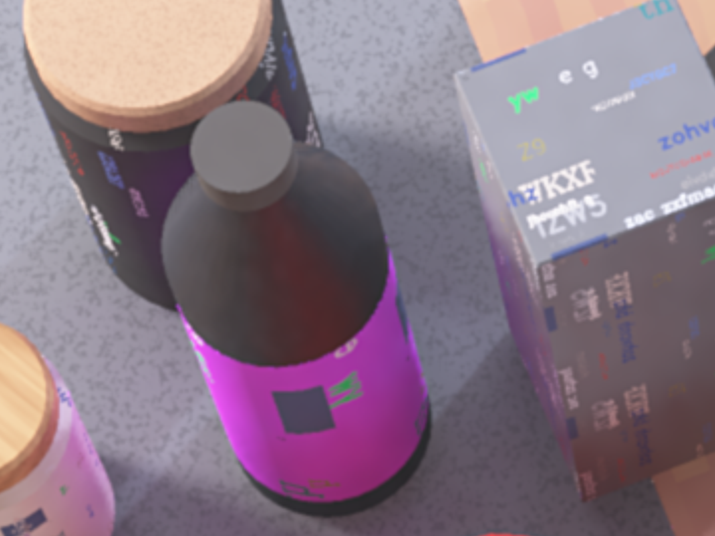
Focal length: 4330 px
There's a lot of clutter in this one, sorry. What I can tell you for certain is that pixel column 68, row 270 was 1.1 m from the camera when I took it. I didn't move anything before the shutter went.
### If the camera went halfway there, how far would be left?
0.55 m

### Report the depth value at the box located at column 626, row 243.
roughly 0.94 m

